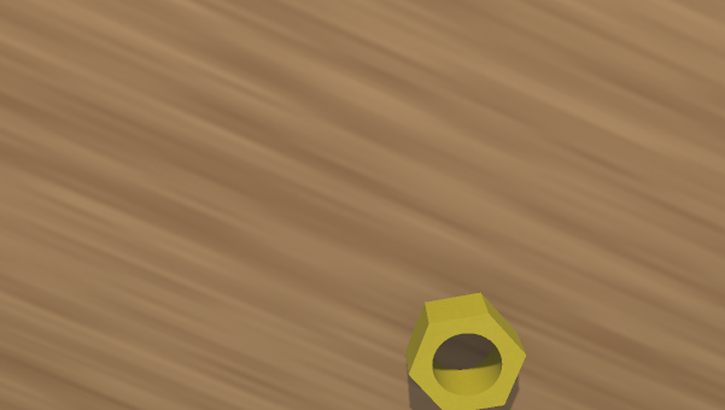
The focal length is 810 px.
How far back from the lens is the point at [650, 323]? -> Roughly 13.5 centimeters.
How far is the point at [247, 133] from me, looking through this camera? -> 12.6 centimeters.
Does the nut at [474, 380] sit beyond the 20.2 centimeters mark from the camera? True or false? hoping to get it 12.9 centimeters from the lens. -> False
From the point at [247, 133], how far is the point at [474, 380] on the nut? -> Roughly 5.4 centimeters in a straight line.
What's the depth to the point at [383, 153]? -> Maybe 12.7 centimeters.
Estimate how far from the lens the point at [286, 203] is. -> Looks like 12.9 centimeters.
